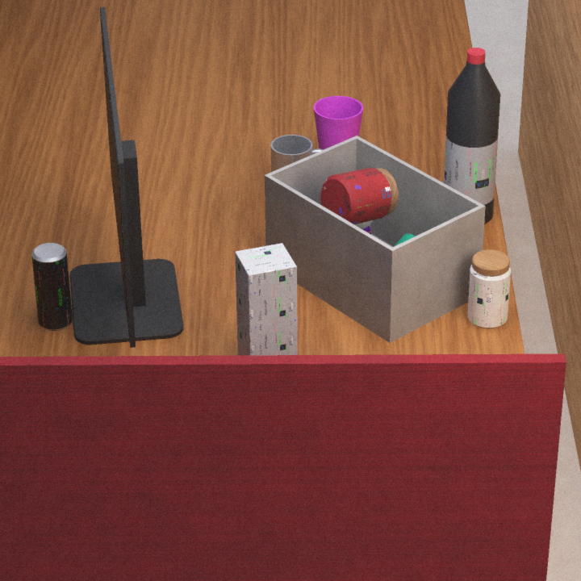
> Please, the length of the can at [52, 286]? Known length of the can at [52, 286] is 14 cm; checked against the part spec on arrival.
14 cm
